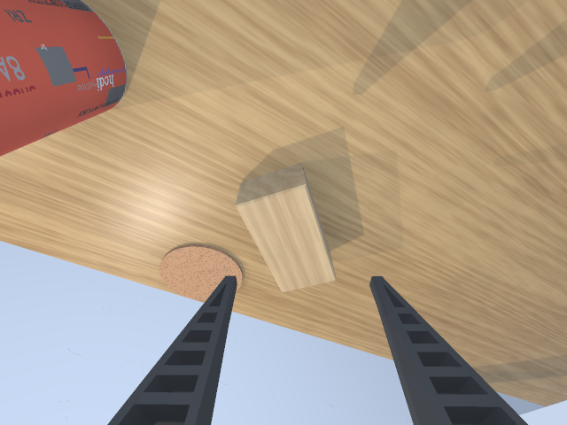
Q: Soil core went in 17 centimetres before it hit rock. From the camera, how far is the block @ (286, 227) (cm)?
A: ~18.9cm
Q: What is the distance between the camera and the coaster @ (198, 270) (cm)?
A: ~26.4cm
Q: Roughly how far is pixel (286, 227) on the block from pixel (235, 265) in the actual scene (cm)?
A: ~10cm
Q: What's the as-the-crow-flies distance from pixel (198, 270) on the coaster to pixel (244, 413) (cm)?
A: ~47.4cm
